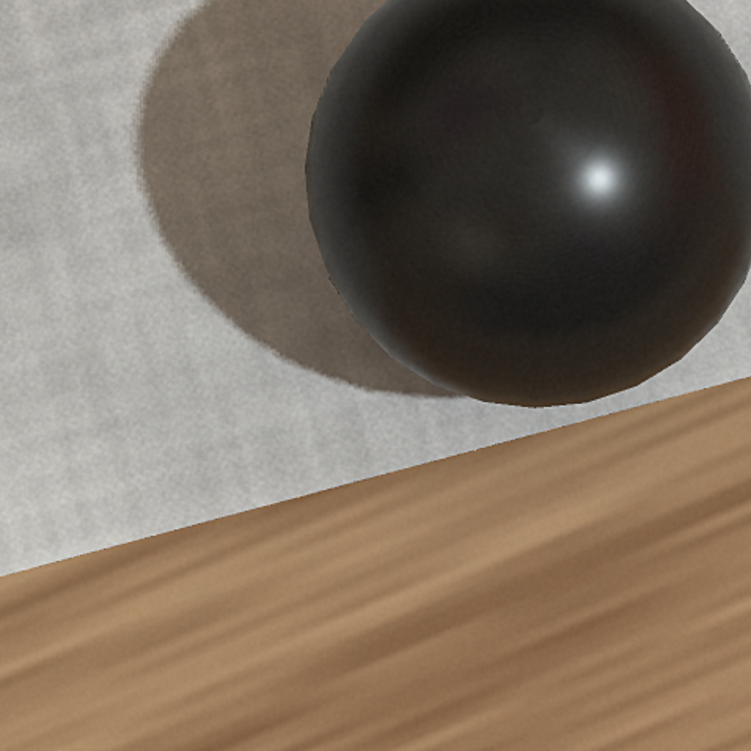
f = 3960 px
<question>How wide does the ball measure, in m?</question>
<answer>0.065</answer>
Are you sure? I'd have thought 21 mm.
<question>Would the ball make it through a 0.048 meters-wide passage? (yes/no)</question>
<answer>No.</answer>
